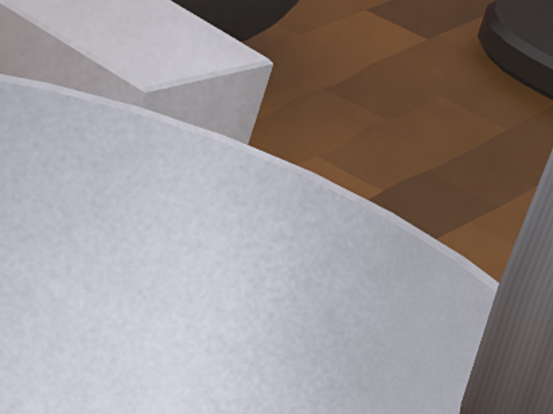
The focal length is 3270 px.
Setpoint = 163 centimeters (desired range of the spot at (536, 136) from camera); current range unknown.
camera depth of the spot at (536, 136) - 78 centimeters.
